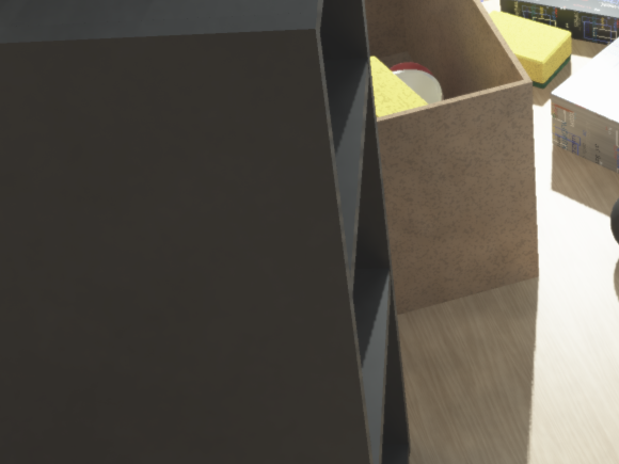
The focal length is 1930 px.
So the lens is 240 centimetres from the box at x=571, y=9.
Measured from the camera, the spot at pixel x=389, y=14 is 239.6 centimetres away.
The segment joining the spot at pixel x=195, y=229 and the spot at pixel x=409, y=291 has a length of 74.1 centimetres.
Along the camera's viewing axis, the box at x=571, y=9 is 240 centimetres out.
